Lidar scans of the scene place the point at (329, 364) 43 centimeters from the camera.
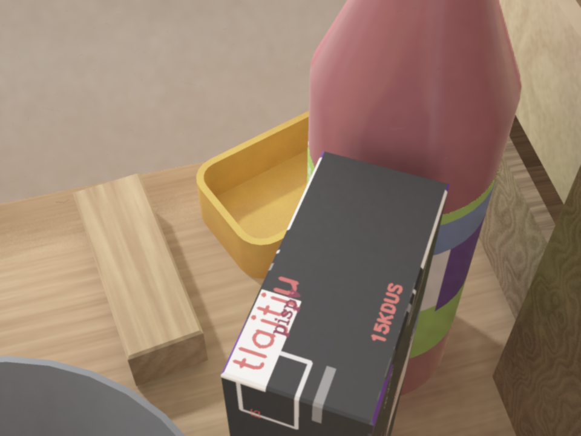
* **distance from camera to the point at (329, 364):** 43 centimeters
